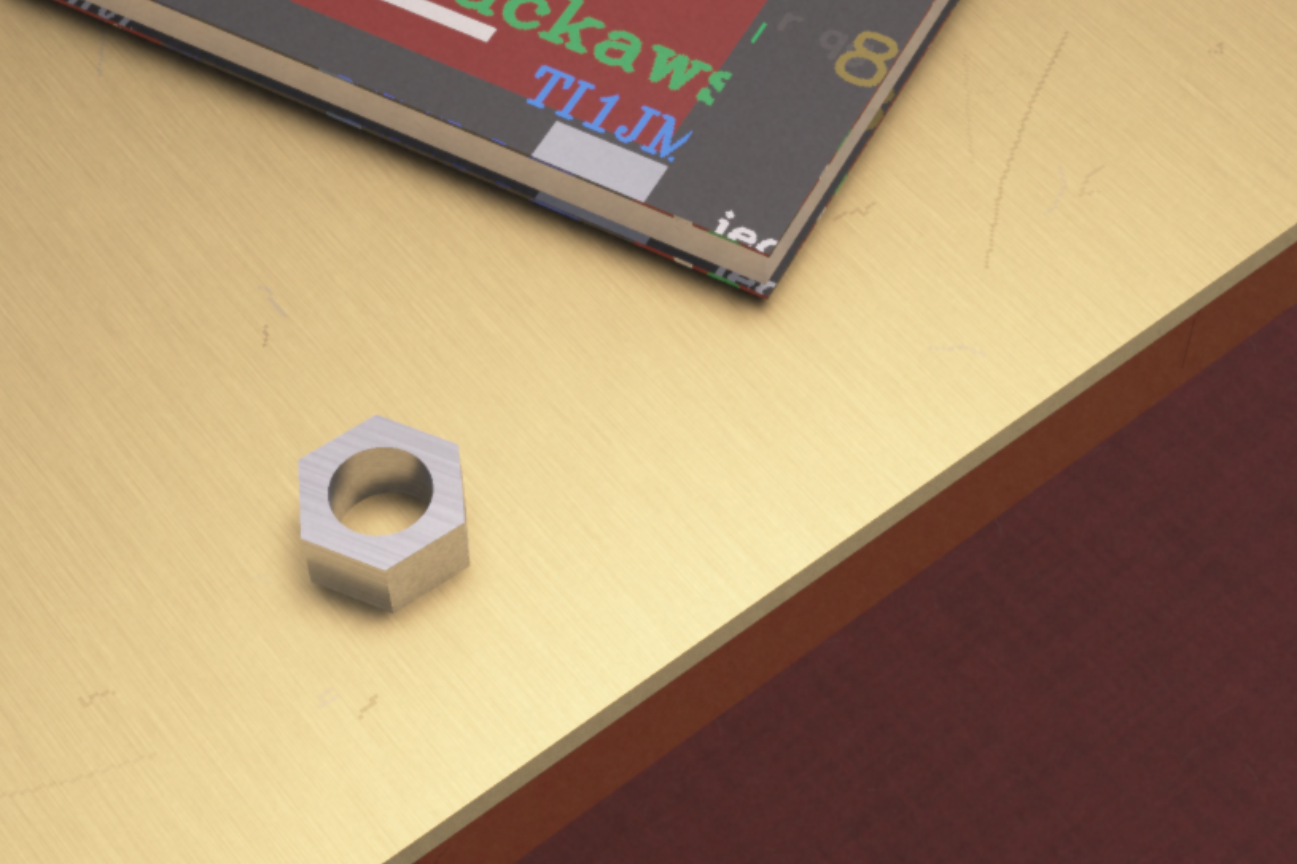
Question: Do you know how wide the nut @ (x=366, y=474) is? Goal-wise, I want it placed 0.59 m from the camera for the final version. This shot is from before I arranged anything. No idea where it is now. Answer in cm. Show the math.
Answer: Depth ≈ 42.5 cm
Endpoints: (301, 519), (465, 507)
Apparent span = √((465 - 301)² + (519 - 507)²) = 164 px
Focal length ≈ 2690 px
Physical span = depth · apparent span / focal length = 42.5 · 164 / 2690 = 2.6 cm
